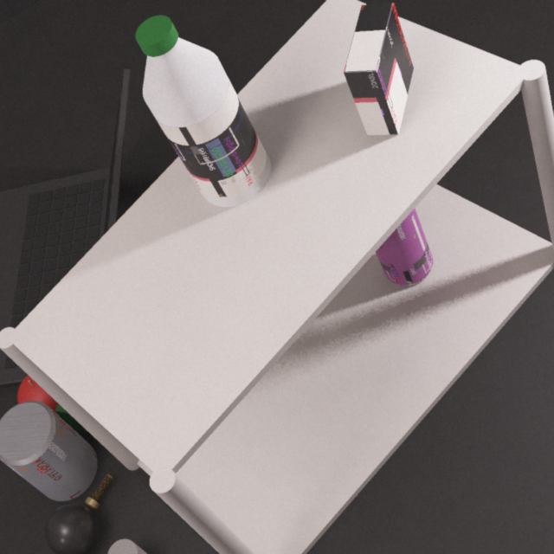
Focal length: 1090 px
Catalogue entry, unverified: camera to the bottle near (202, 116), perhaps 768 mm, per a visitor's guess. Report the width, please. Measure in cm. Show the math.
Distance ≈ 87.0 cm
Endpoints: (162, 128), (234, 91)
Span in the image = √((234 - 162)² + (128 - 91)²) = 81 px
Physical span = distance · span in the image / focal length = 87.0 · 81 / 1090 = 6.5 cm
